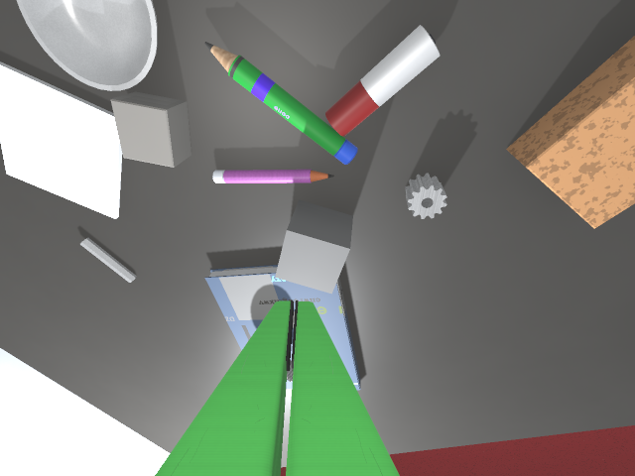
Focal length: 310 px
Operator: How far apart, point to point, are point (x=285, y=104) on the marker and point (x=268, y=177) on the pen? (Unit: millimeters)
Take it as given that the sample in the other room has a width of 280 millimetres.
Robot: approximately 51 millimetres
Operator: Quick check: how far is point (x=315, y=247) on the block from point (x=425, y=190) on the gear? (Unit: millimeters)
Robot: approximately 78 millimetres
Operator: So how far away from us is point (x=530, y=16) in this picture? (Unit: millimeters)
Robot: approximately 158 millimetres
